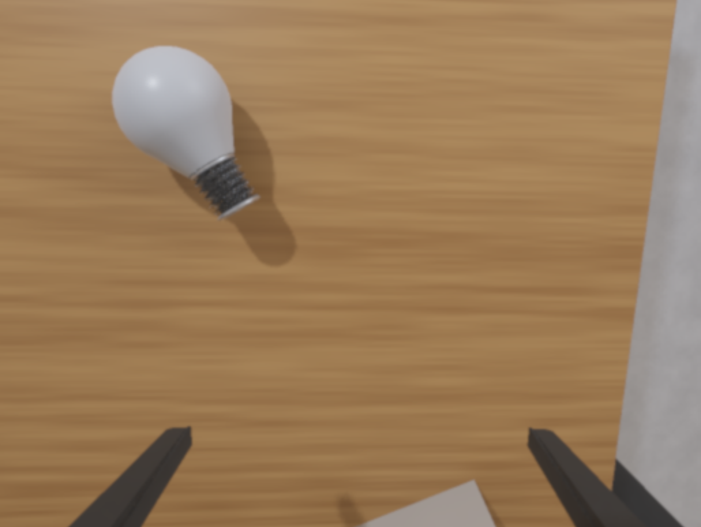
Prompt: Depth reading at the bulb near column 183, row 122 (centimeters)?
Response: About 14.7 cm

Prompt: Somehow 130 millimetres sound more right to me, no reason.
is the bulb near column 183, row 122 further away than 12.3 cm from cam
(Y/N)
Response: Y

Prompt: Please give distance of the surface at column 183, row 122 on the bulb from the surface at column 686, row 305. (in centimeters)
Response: About 113.5 cm

